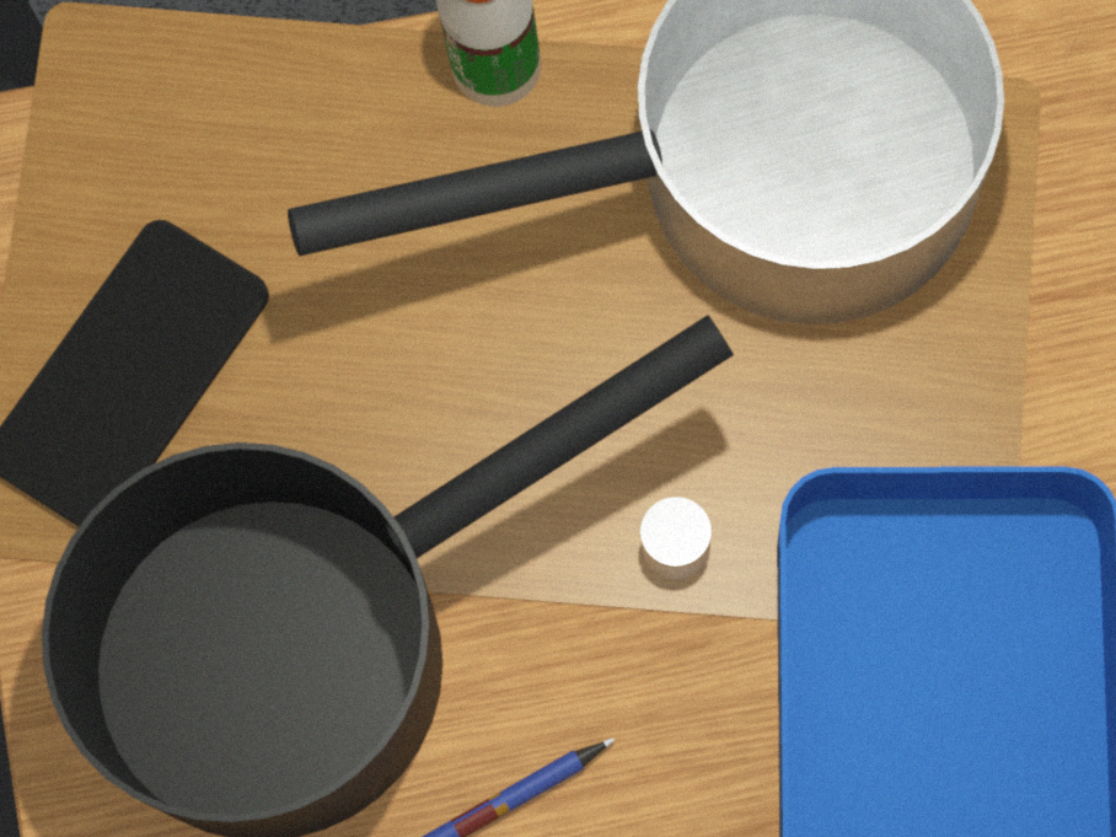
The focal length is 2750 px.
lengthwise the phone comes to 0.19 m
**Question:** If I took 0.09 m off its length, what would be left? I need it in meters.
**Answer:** 0.1 m

